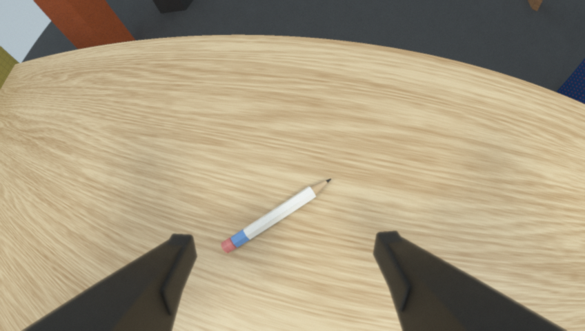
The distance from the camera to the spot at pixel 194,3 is 1.796m.
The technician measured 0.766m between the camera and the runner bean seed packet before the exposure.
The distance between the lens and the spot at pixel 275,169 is 0.217m.
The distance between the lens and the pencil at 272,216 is 0.194m.
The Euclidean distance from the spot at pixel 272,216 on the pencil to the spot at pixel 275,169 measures 0.04m.
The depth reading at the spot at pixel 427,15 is 1.4m.
